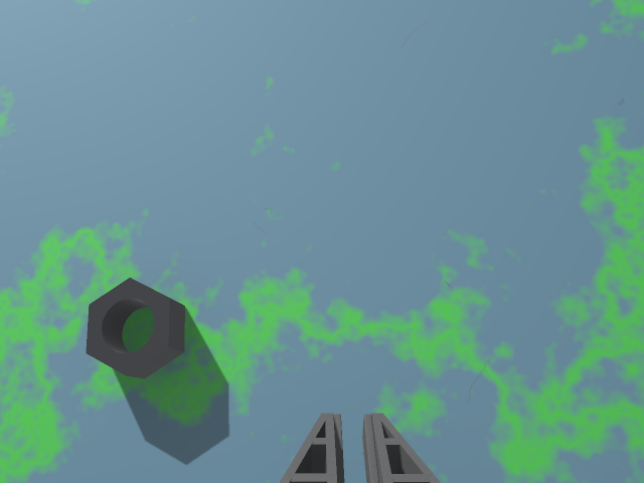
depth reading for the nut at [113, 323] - 7.3 inches
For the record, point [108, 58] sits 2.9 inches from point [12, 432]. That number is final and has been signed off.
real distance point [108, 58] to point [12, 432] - 2.9 inches
